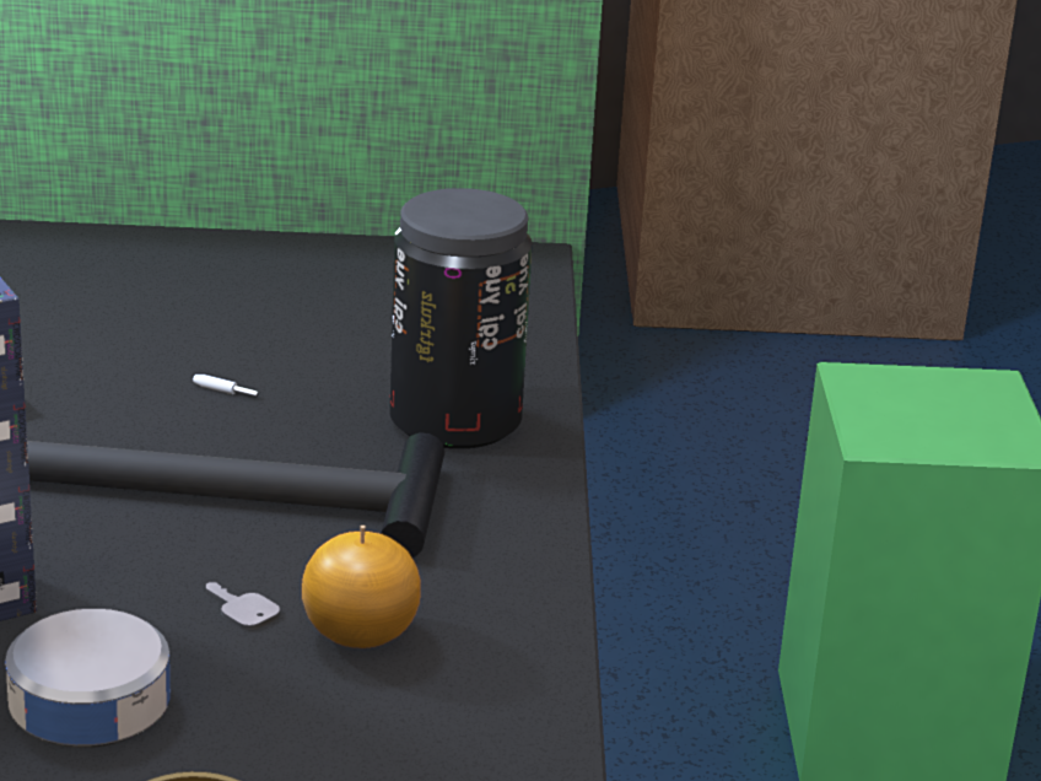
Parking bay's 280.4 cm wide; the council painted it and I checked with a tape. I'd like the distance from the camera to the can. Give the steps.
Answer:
Real size: about 8.4 cm
Edge pixels: (6, 678), (170, 678)
Apparent size = 170 - 6 = 164 px
Focal length: about 2200 px
Depth = focal length * real size / apparent size = 2200 * 8.4 / 164 = 112.7 cm
